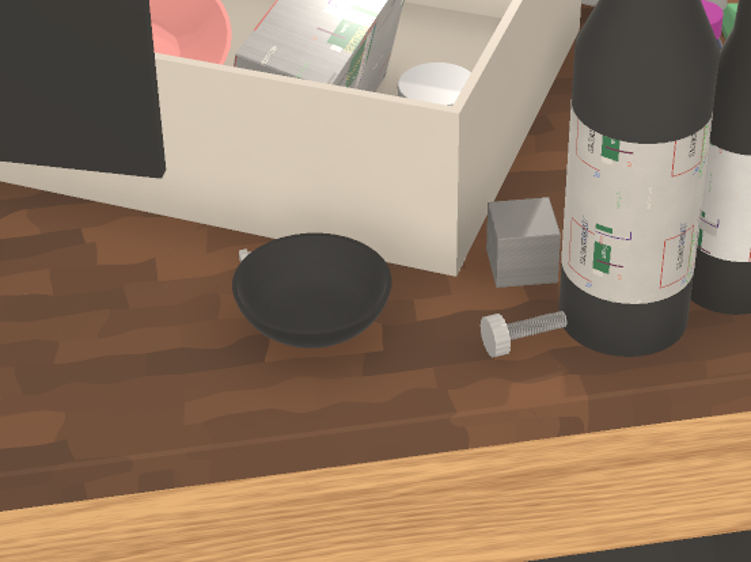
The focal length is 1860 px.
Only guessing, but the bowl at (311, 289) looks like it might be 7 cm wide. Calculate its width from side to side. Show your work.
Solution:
Depth ≈ 108.6 cm
Opposite edges: (232, 291), (389, 291)
Size in the image = 389 - 232 = 157 px
Physical size = depth · size in the image / focal length = 108.6 · 157 / 1860 = 9.2 cm
